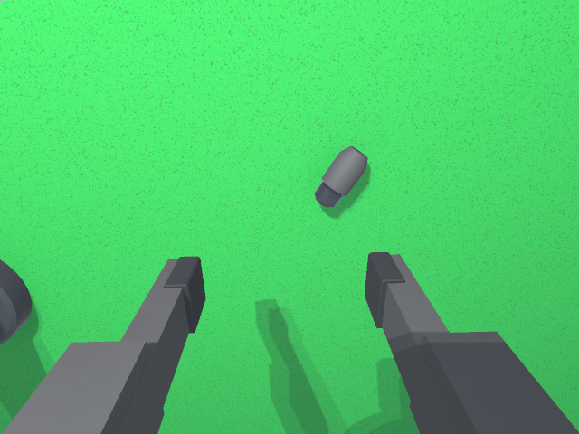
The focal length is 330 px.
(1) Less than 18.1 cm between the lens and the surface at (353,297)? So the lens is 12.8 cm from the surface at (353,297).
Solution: Yes
